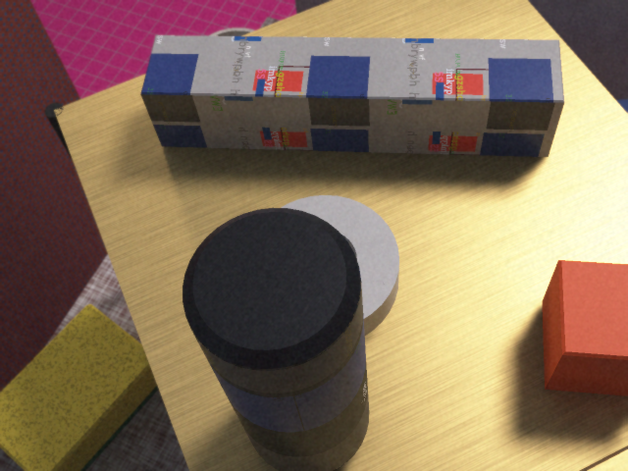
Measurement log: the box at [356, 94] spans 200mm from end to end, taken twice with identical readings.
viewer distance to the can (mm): 219
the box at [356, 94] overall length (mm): 200
